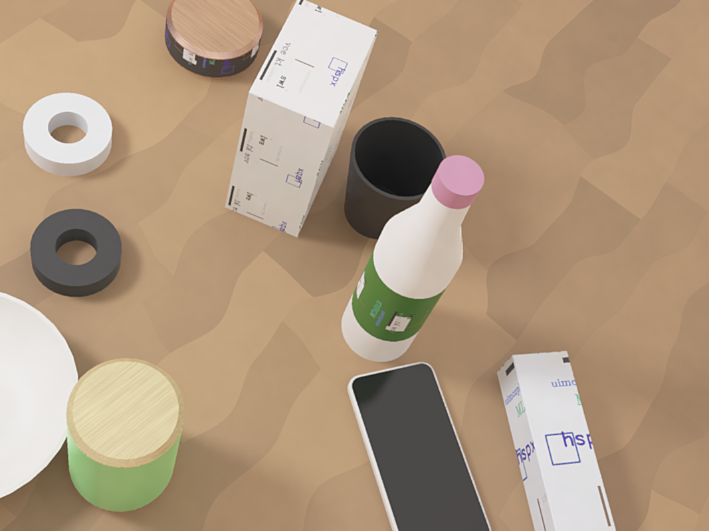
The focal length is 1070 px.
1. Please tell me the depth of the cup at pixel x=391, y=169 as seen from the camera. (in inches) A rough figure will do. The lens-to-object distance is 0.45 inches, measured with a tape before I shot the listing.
I think there's been a mix-up: it looks like 36 inches, not 0.45 inches.
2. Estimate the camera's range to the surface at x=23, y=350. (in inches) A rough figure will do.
31 inches
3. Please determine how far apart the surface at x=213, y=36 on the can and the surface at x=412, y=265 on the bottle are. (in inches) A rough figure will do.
13 inches
